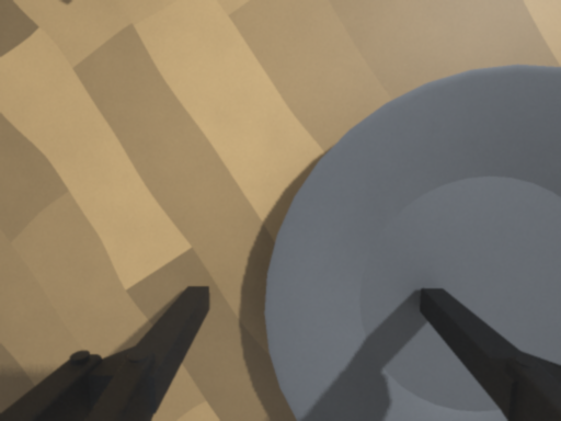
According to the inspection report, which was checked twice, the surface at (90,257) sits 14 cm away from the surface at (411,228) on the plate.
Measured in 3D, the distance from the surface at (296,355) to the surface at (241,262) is 4 cm.
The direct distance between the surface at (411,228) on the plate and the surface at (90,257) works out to 14 cm.
